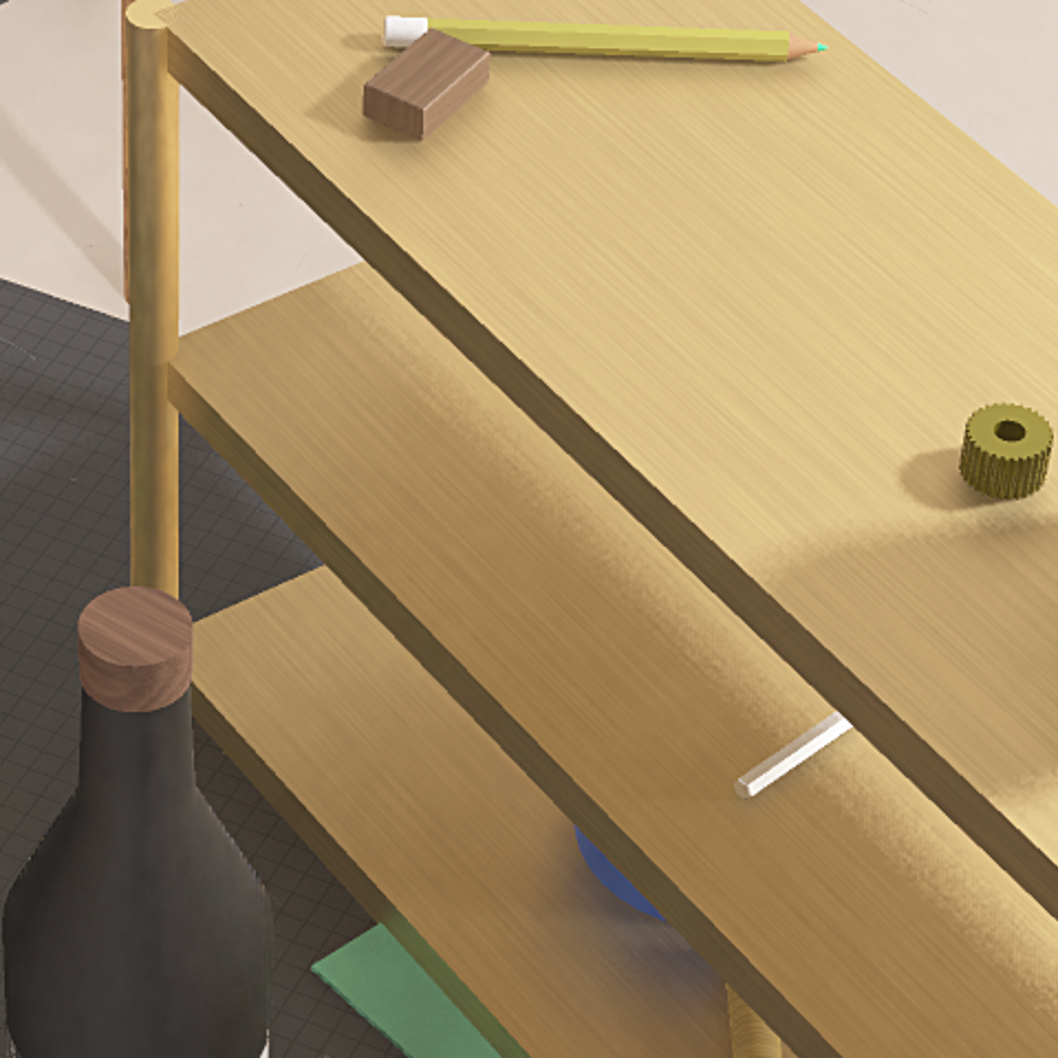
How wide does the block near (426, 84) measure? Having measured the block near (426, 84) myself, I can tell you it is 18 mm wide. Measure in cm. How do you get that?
Real span ≈ 1.8 cm (your figure)
Answer: 1.8 cm
